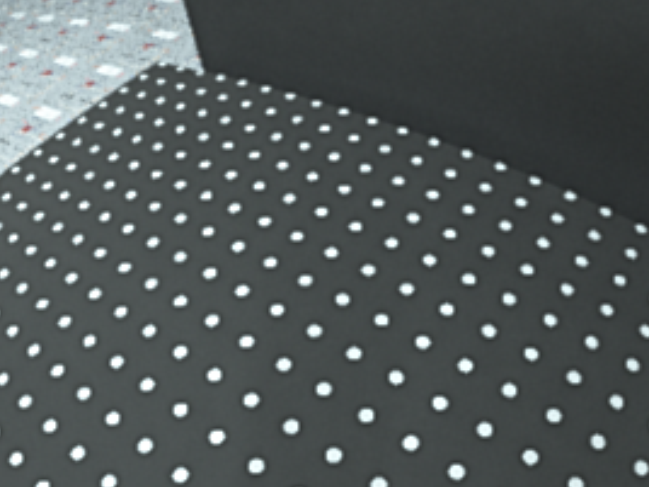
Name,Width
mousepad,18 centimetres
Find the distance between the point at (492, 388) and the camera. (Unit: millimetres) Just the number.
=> 375
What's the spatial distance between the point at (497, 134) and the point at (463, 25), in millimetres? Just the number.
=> 118
